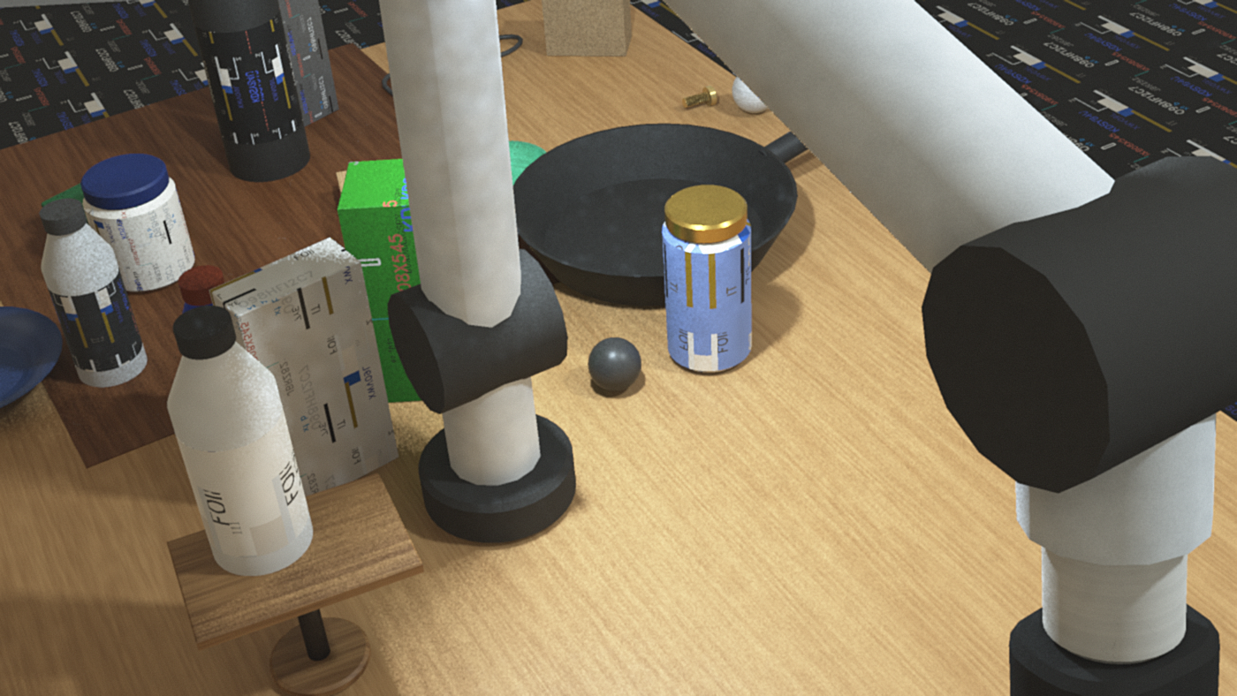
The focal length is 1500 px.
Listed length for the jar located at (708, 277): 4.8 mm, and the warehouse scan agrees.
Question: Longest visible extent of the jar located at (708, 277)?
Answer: I think there's been a mix-up: it looks like 139 mm, not 4.8 mm.

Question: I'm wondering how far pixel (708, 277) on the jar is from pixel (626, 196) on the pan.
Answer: 275 mm

